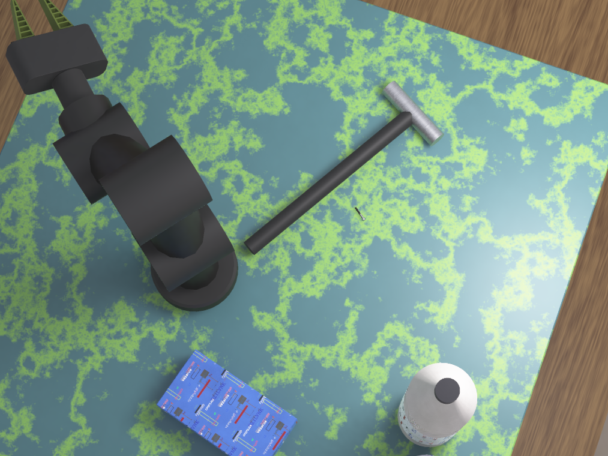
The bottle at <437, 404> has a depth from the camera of 1.65 m.
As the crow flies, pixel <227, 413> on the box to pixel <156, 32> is 0.6 m.
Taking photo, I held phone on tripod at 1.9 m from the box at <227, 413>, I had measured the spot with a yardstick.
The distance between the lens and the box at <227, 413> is 1.9 m.
